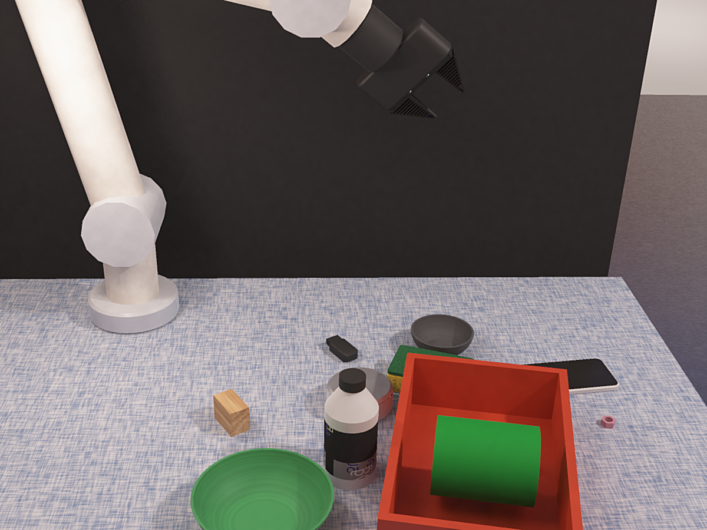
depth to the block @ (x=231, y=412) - 109 centimeters
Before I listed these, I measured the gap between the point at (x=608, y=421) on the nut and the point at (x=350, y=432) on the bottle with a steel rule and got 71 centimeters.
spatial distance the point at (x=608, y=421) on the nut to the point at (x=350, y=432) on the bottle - 71 centimeters
